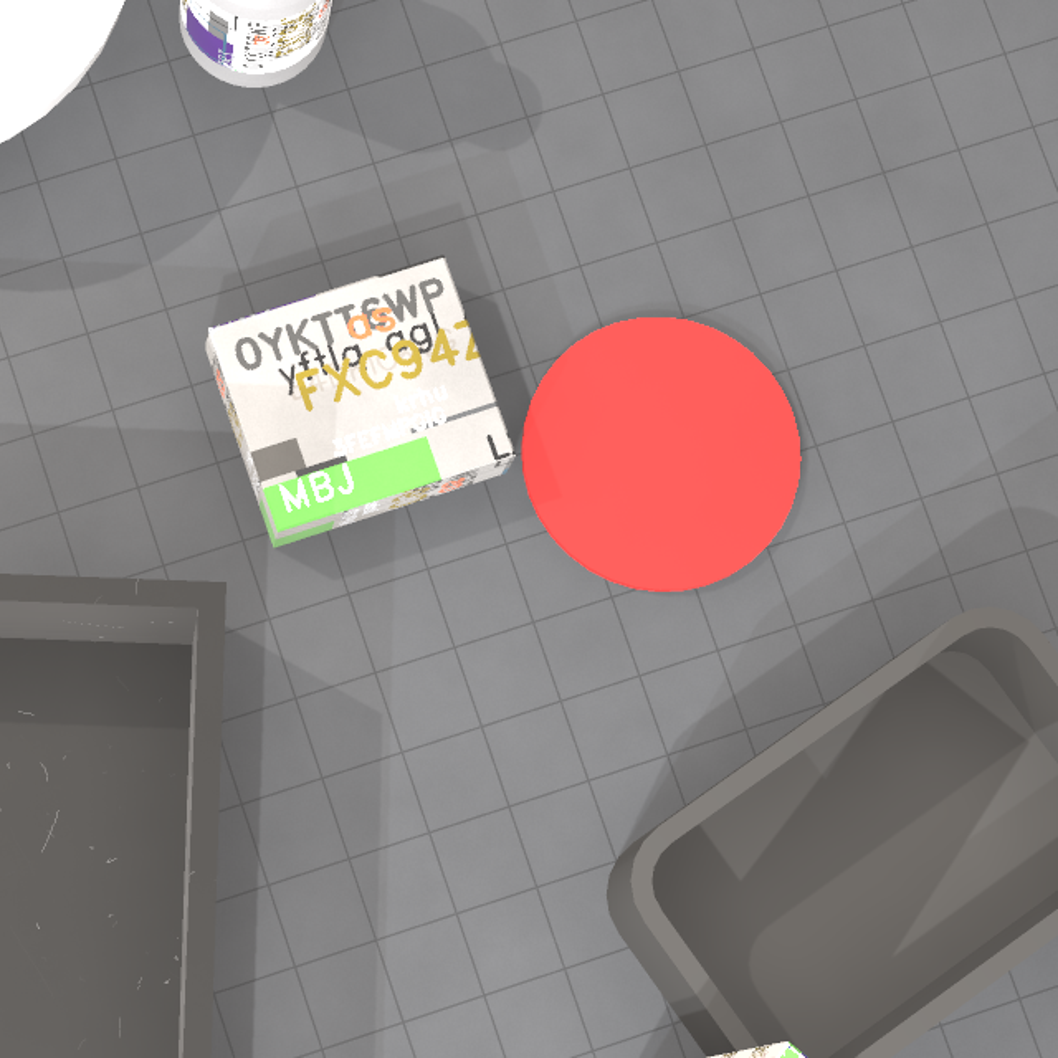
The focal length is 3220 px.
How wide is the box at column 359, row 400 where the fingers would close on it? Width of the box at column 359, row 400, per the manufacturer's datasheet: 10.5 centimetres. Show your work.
Real size = 10.5 cm (from the question)
So the width is 10.5 cm.
